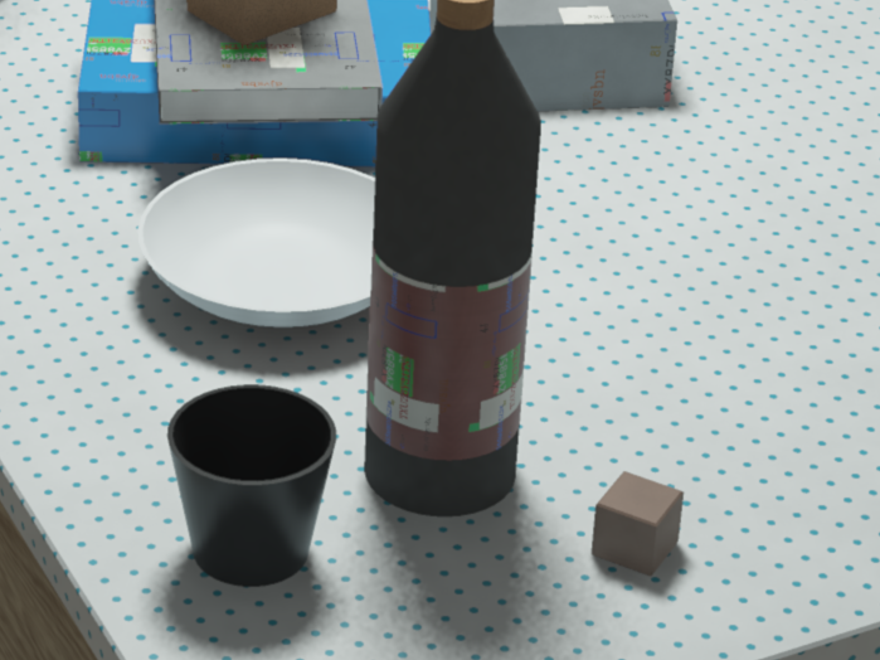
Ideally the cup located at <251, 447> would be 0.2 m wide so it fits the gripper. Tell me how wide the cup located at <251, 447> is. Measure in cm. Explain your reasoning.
Distance ≈ 151.7 cm
Edges: (182, 500), (328, 467)
Span in pixels = √((328 − 182)² + (500 − 467)²) = 150 px
Focal length ≈ 2840 px
Real span = distance × span in pixels ÷ focal length = 151.7 × 150 ÷ 2840 = 8.0 cm
